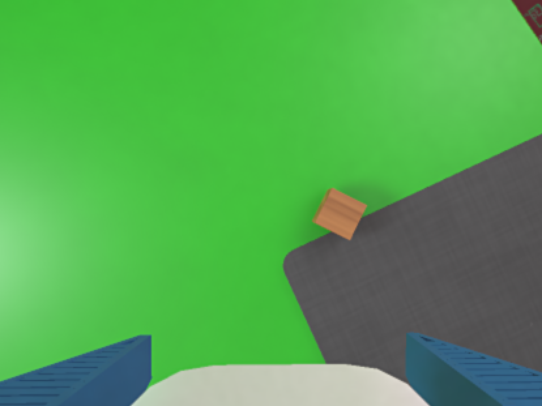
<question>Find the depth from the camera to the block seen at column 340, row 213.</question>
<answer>27 cm.</answer>
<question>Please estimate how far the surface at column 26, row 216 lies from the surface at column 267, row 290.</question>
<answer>17 cm.</answer>
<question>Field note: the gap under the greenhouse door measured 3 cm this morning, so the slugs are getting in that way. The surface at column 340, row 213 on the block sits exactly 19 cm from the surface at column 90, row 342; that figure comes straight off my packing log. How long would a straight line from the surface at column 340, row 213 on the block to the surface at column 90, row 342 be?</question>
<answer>19 cm.</answer>
